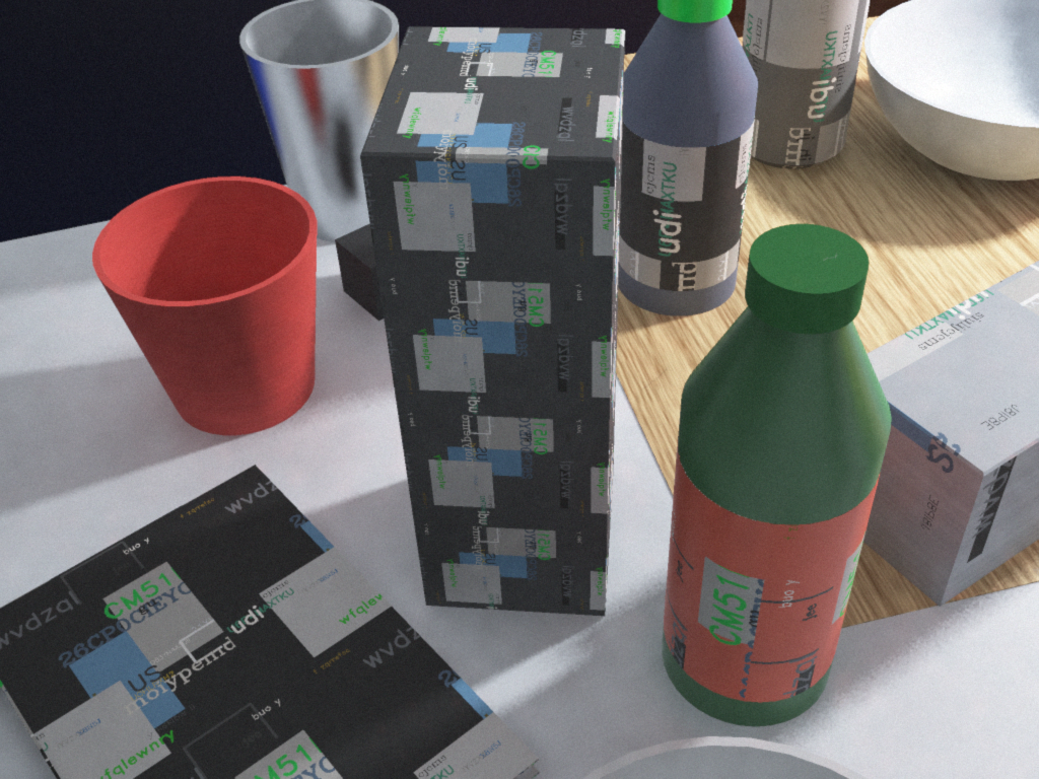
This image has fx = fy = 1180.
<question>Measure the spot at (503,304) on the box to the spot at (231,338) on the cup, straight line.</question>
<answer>16.6 cm</answer>
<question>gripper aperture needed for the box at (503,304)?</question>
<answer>6.8 cm</answer>
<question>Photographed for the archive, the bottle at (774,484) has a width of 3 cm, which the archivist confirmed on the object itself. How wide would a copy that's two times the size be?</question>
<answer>6 cm</answer>
